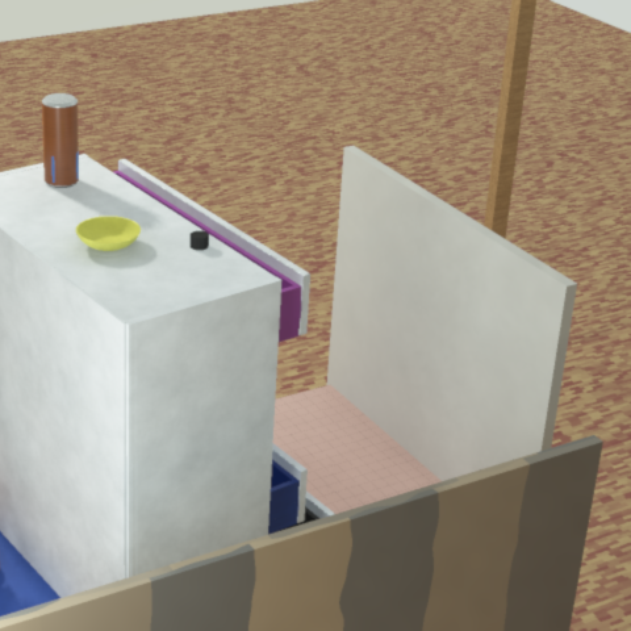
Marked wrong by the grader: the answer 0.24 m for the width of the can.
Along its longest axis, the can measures 0.14 m.
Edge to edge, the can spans 0.05 m.
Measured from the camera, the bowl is 2.08 m away.
